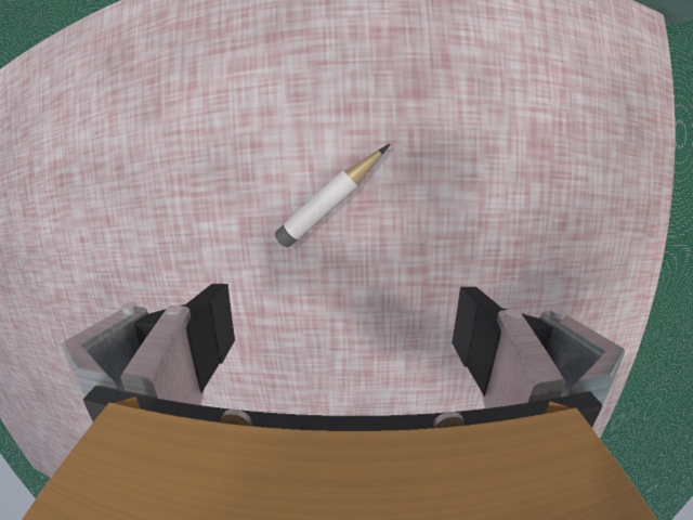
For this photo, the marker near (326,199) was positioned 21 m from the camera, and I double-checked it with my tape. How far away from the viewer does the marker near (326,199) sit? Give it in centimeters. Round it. Roughly 21 cm. The 21 m figure must have the wrong number or unit.
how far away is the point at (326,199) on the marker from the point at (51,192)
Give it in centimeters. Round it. Around 27 cm
